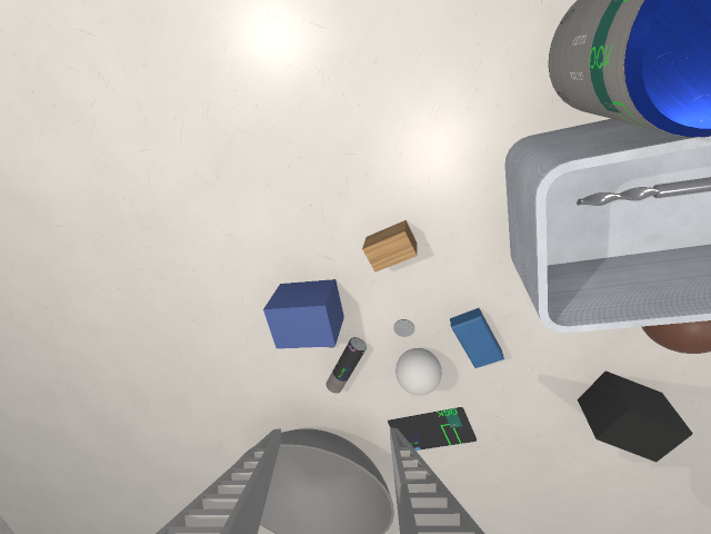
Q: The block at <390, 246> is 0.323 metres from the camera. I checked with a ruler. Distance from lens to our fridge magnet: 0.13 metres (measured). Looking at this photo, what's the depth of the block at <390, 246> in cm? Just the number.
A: 32.3
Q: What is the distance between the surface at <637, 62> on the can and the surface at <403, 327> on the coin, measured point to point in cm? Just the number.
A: 28.5
